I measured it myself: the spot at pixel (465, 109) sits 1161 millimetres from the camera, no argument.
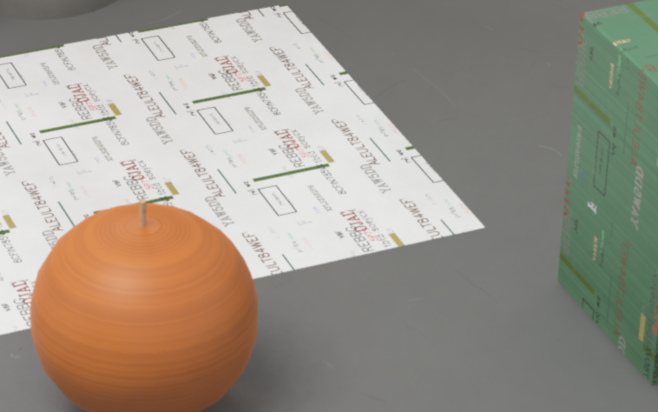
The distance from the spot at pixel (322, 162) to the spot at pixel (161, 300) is 224 millimetres.
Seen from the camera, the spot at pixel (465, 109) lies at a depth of 1161 millimetres.
